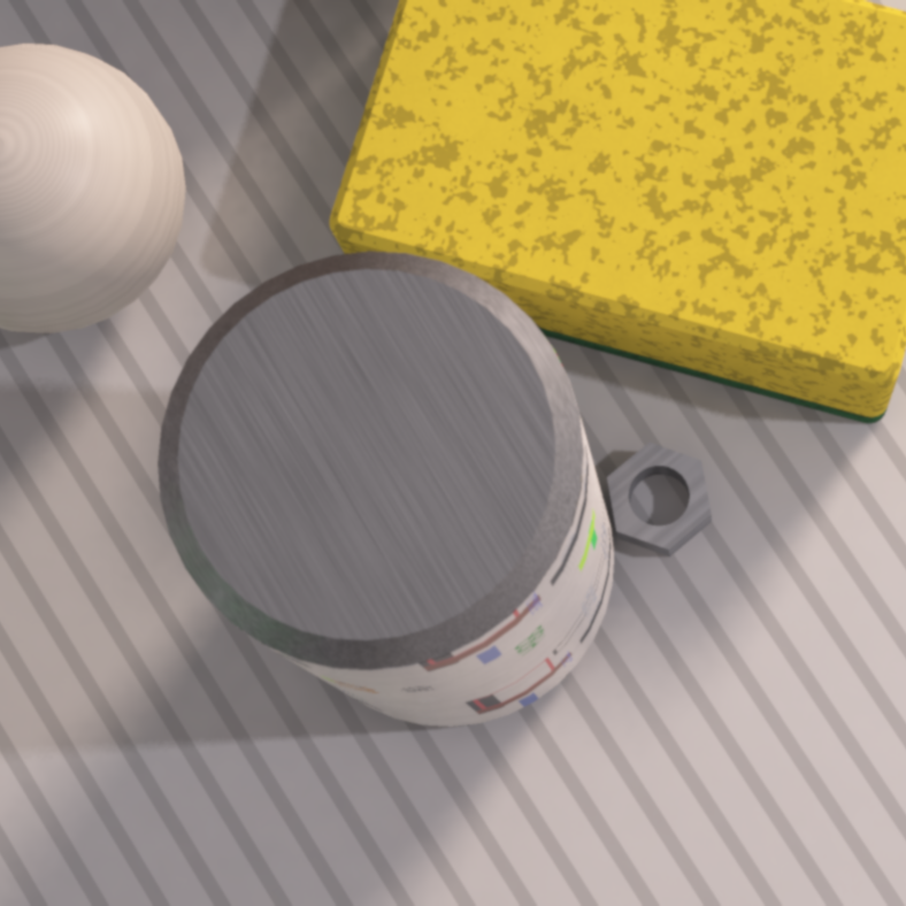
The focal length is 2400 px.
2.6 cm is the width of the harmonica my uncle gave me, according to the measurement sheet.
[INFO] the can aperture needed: 6.5 cm
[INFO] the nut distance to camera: 48.1 cm
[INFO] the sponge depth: 46.1 cm
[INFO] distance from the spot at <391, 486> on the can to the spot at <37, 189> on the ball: 12.3 cm
